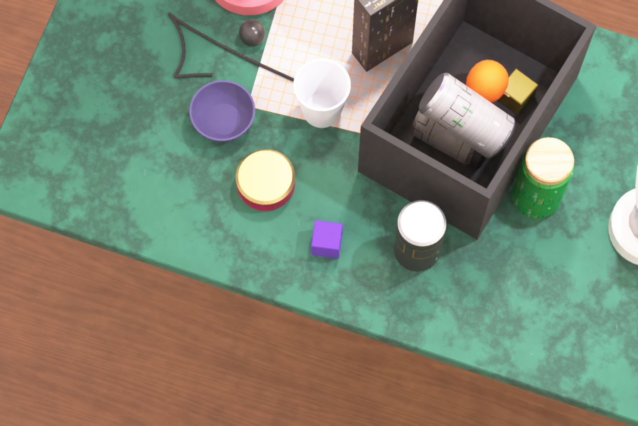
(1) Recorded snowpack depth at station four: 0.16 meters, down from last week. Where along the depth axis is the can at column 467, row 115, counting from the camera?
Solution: The camera is 2.13 meters from the can at column 467, row 115.
